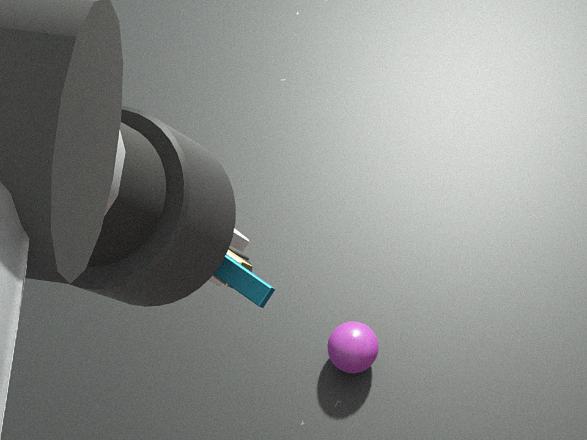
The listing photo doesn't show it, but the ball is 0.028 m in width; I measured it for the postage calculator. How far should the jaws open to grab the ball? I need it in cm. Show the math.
Actual span = 2.8 cm, as given
So the width is 2.8 cm.
